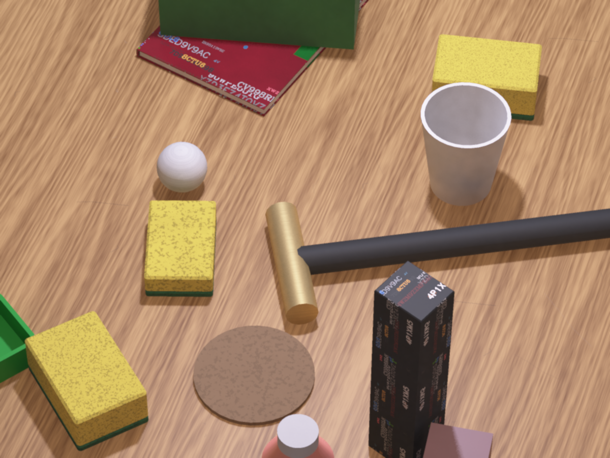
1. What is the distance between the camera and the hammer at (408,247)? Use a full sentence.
The distance between the lens and the hammer at (408,247) is 1.96 m.
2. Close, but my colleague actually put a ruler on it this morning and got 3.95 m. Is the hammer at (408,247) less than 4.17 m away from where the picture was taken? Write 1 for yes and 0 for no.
1
